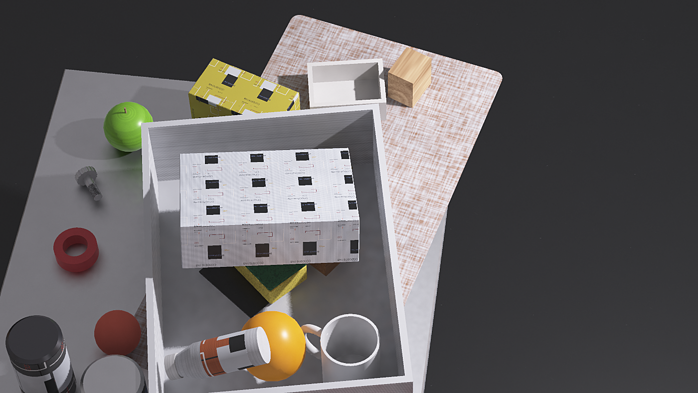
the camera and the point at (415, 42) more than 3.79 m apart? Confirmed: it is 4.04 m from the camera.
yes
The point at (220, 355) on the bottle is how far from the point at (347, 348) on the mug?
0.23 m
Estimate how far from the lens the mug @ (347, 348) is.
Depth: 2.6 m.
